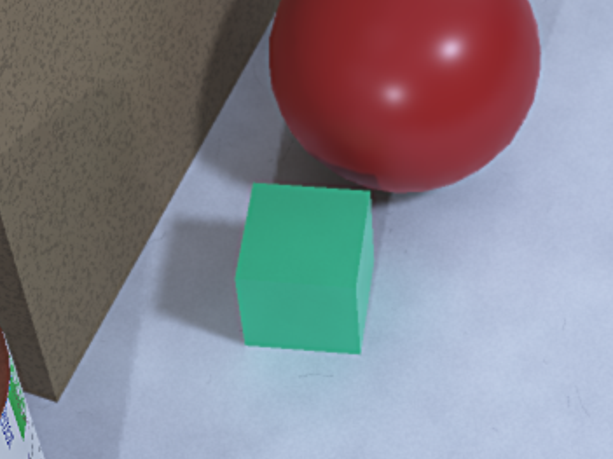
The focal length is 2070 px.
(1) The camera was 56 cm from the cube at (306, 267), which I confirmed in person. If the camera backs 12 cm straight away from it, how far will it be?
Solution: That would be 68 cm.
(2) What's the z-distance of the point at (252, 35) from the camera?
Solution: The depth is 65 cm.
